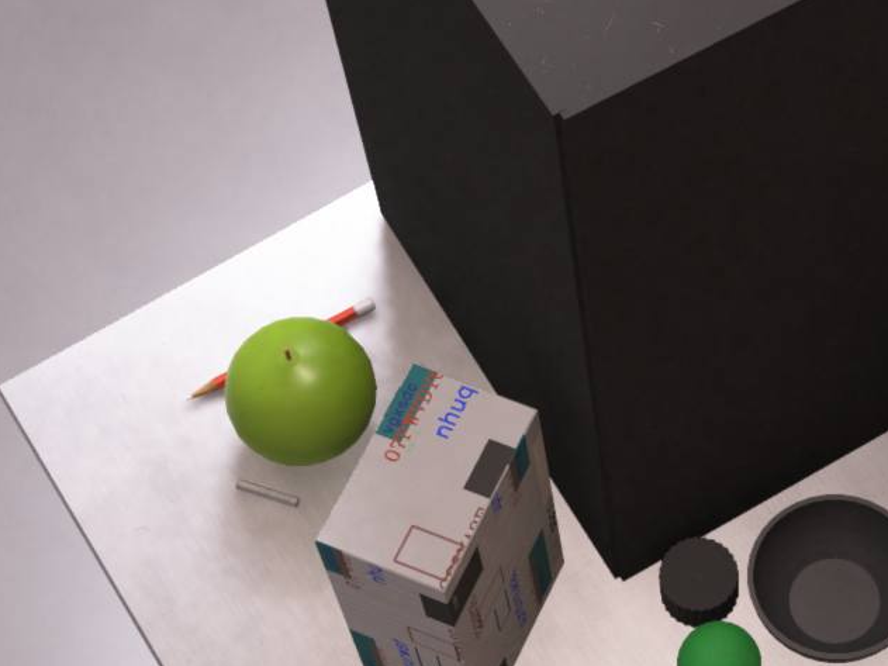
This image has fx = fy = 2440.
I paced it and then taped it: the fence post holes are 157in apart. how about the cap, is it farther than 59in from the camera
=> no
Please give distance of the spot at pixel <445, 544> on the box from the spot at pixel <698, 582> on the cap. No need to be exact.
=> 8in
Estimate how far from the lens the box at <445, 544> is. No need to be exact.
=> 43in
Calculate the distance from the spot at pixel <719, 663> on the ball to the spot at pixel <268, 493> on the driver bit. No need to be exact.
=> 11in
